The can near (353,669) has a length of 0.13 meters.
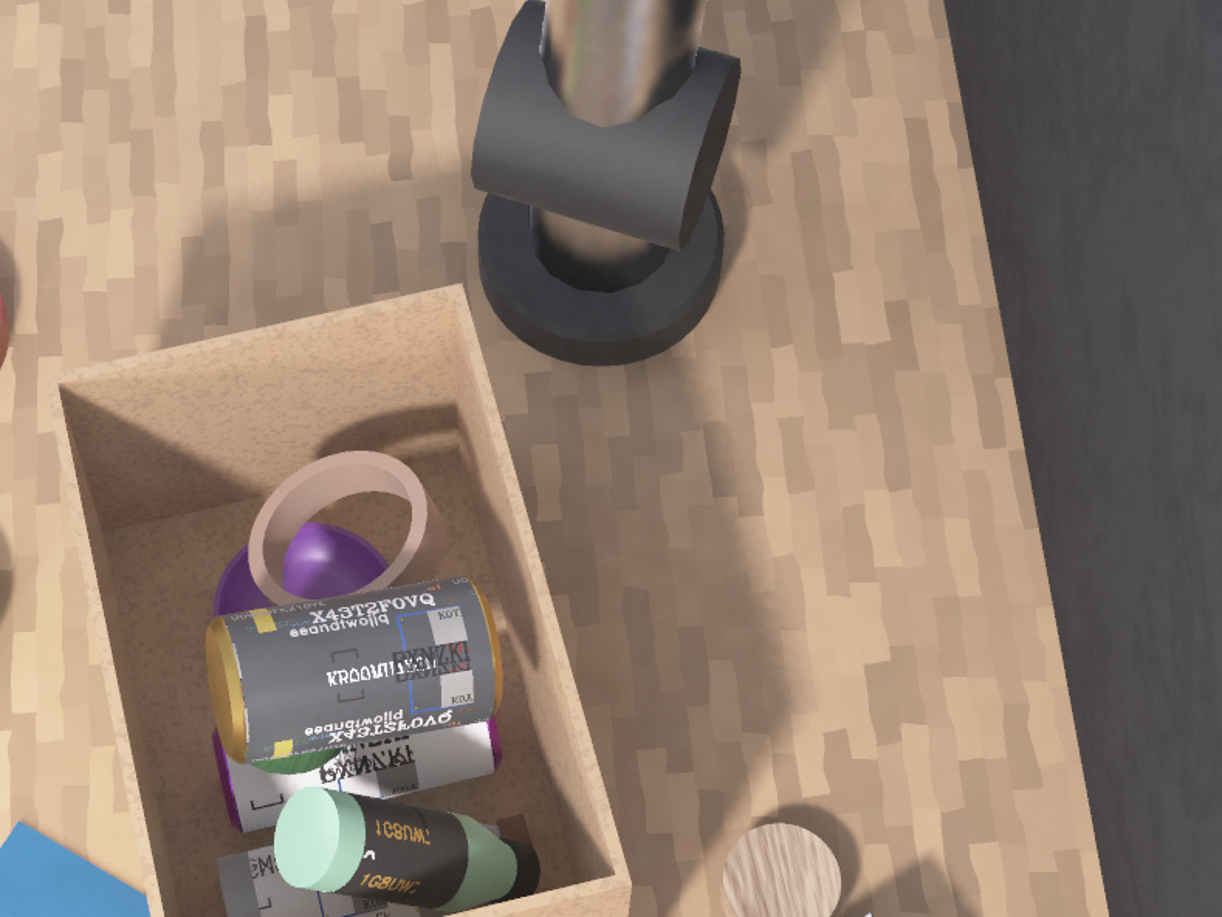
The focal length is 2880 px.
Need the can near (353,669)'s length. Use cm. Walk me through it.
True span = 13.0 cm (from the question)
There's nothing to calculate: the length is 13.0 cm.
